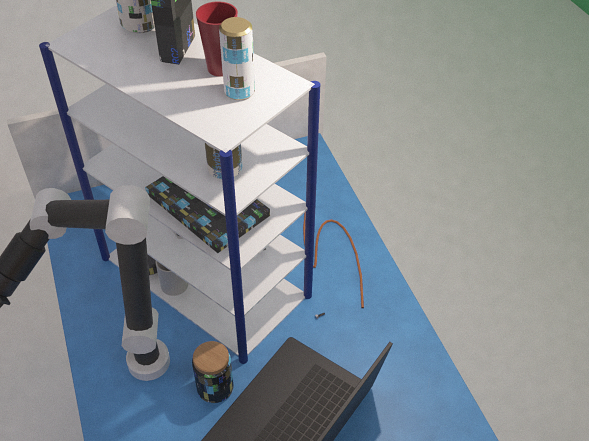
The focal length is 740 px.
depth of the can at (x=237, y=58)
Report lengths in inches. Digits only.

47.2

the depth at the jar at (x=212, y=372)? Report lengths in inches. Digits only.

58.3

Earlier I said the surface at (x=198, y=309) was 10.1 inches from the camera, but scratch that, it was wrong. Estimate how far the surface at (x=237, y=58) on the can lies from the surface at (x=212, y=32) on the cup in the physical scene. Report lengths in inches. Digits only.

3

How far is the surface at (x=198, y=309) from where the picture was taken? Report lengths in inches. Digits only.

68.1

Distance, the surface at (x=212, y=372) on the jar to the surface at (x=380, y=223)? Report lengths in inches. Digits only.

62.7

